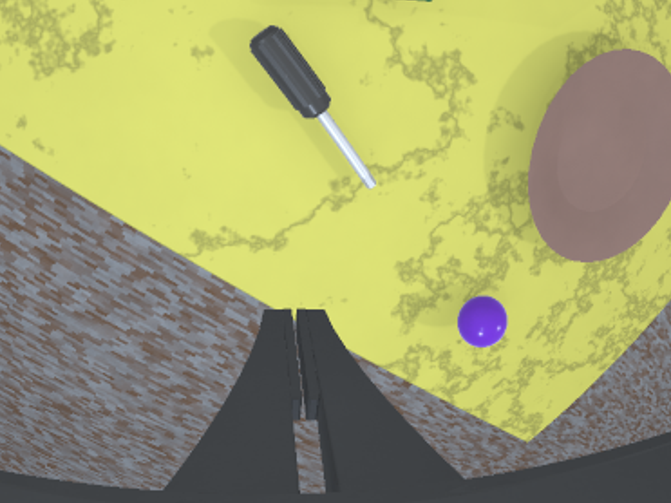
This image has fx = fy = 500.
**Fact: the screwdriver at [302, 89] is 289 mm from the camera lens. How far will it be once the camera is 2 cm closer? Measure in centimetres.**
26.9 cm

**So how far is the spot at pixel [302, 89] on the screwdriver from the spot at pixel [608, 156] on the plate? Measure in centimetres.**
26.5 cm

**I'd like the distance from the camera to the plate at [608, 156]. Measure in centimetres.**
37.3 cm

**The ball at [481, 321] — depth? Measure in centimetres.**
38.5 cm

